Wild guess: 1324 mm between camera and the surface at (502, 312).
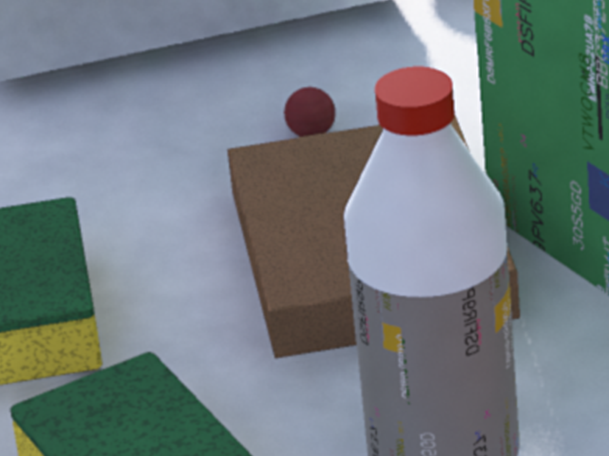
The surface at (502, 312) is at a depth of 1178 mm.
